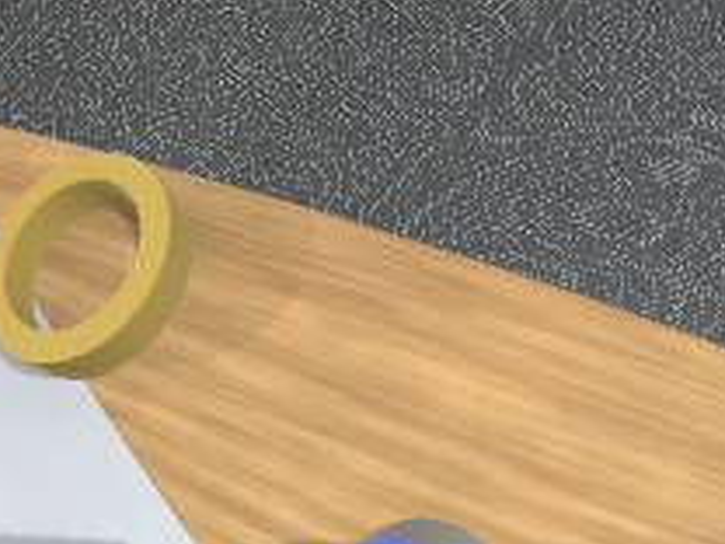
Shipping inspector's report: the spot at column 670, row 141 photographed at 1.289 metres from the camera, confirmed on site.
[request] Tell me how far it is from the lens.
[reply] 1.289 metres
